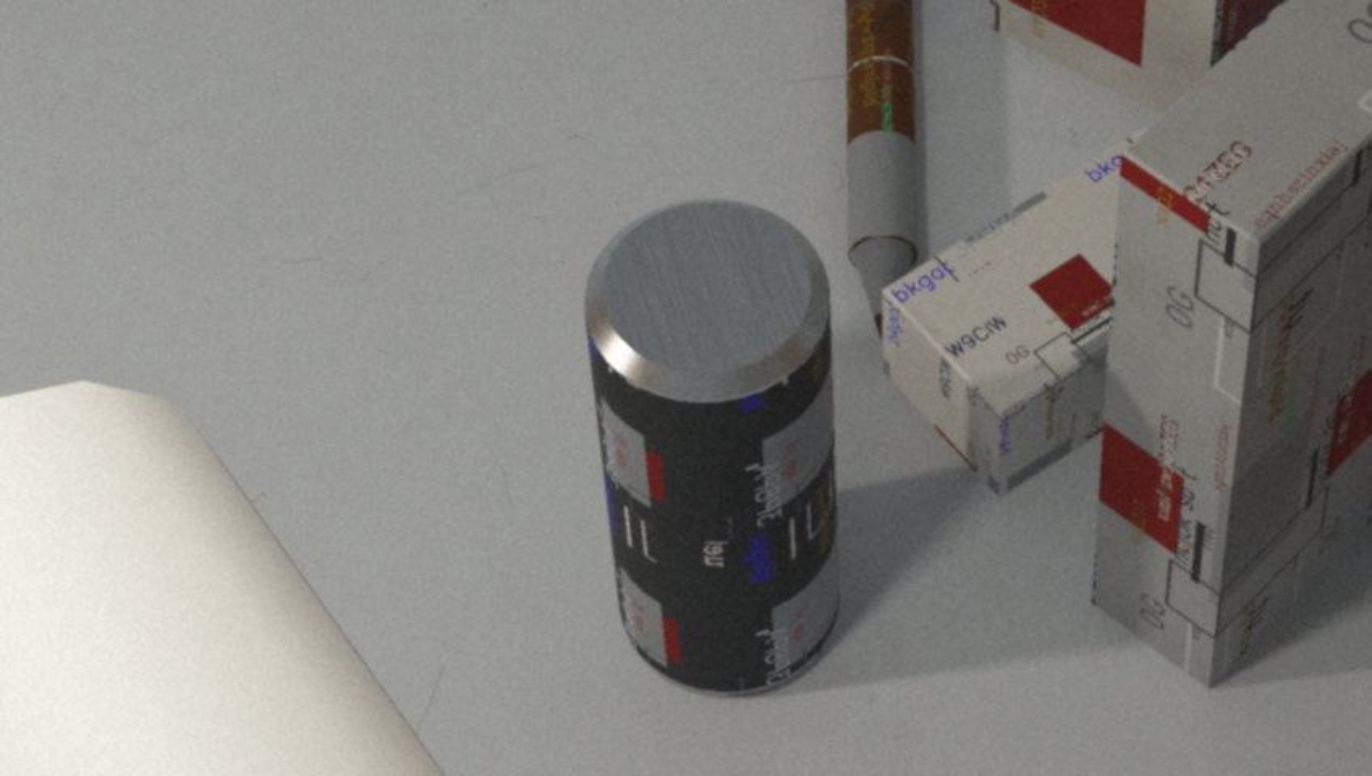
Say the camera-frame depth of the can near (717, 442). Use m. The can near (717, 442) sits about 0.898 m away.
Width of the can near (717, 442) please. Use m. Somewhere near 0.052 m.
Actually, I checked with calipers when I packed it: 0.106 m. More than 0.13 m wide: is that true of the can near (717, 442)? no
